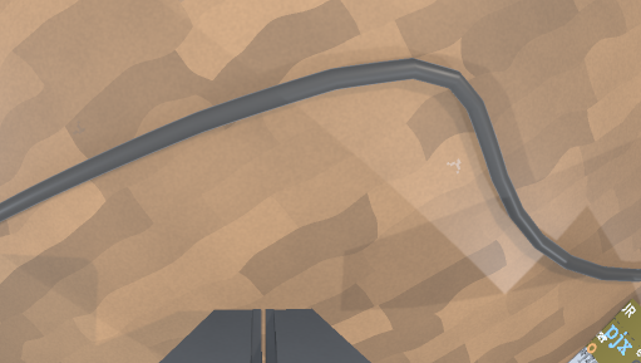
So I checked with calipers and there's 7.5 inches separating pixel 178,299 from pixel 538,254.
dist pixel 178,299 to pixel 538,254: 7.5 inches.
